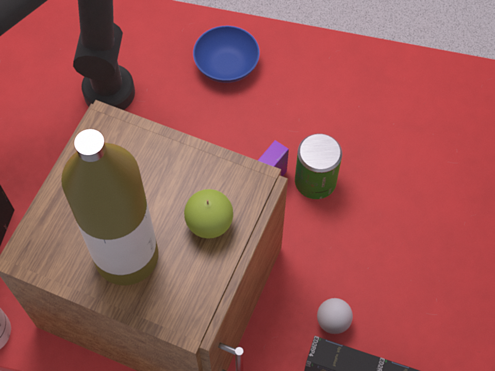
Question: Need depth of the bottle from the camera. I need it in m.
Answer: approx. 0.945 m

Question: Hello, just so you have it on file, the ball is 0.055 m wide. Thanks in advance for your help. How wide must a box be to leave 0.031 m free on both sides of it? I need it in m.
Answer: 0.117 m

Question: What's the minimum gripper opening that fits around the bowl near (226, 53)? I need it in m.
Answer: approx. 0.123 m

